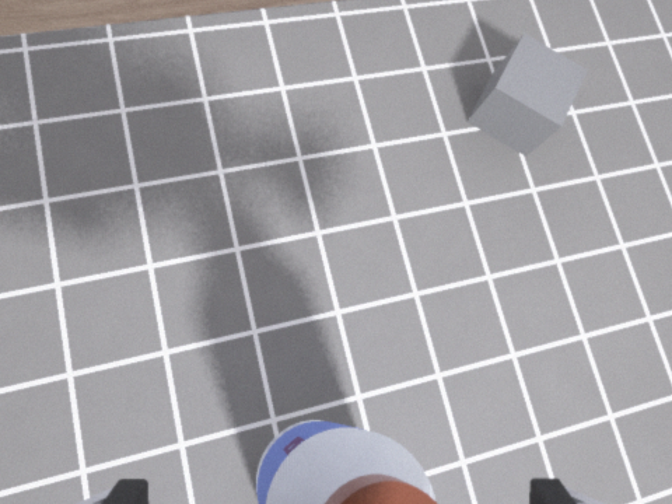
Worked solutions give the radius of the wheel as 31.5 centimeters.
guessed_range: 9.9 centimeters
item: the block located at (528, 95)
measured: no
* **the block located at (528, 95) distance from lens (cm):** 27.1
